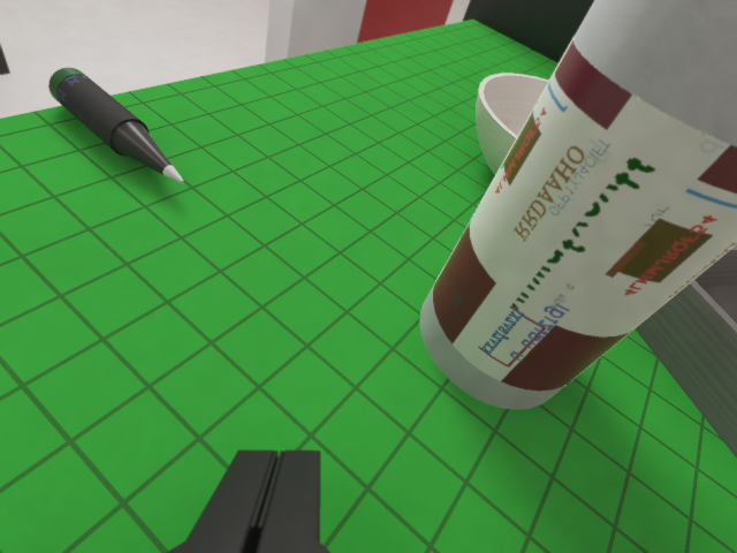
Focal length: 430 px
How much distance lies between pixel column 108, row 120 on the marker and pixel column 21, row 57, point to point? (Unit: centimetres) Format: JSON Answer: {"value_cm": 182.3}
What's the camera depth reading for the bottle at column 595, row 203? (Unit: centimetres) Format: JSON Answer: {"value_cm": 10.1}
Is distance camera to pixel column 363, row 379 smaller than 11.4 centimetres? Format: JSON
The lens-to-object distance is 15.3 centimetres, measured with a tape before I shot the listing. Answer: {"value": false}
